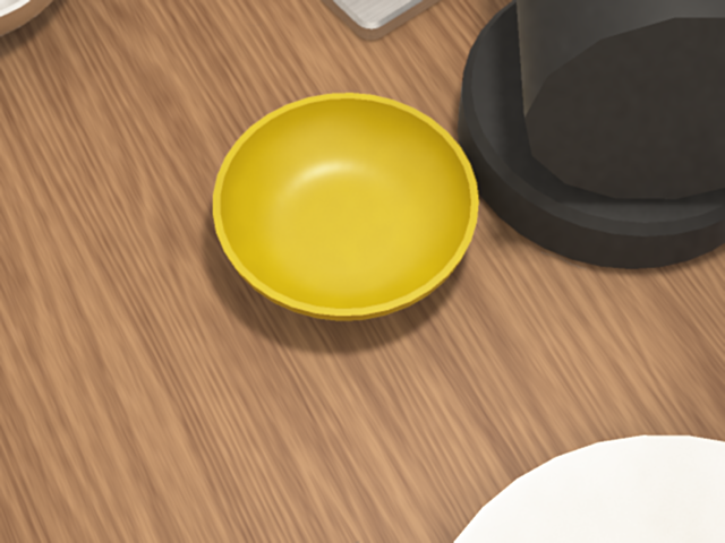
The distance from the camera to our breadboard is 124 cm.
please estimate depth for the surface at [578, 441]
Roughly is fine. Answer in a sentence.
The surface at [578, 441] has a depth from the camera of 46 cm.
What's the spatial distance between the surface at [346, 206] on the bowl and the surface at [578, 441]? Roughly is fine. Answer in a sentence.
The vector from the surface at [346, 206] on the bowl to the surface at [578, 441] has a length of 14 cm.
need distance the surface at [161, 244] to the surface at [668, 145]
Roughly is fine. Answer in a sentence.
The Euclidean distance from the surface at [161, 244] to the surface at [668, 145] measures 22 cm.
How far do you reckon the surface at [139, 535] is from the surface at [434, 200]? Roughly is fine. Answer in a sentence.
A straight line from the surface at [139, 535] to the surface at [434, 200] would be 19 cm long.
